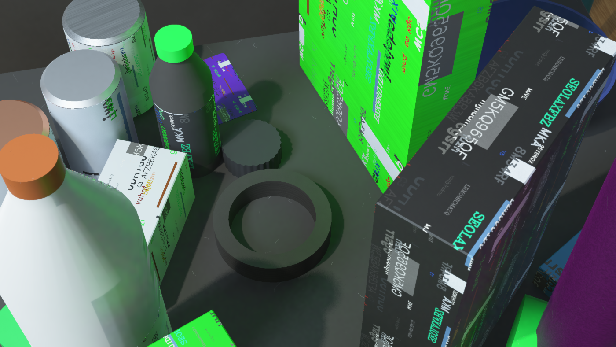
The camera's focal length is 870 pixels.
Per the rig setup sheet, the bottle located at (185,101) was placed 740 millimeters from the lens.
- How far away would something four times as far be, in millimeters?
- 2960 mm.
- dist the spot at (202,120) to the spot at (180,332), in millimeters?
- Roughly 294 mm.
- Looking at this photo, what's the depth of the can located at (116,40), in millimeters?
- Roughly 784 mm.
